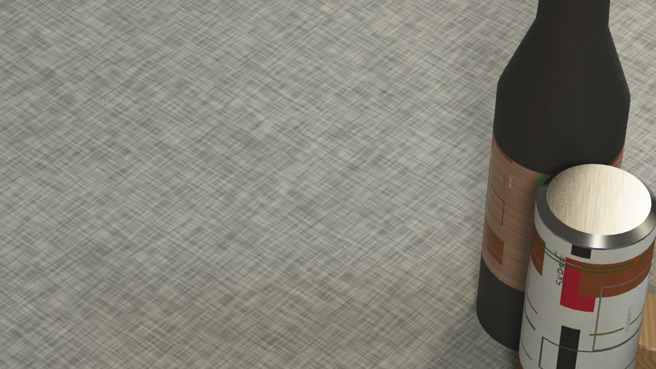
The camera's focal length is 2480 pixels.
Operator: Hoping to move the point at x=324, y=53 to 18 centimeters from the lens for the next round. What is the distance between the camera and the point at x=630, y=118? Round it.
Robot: 131 centimeters
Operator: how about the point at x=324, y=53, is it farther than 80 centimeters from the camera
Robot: yes
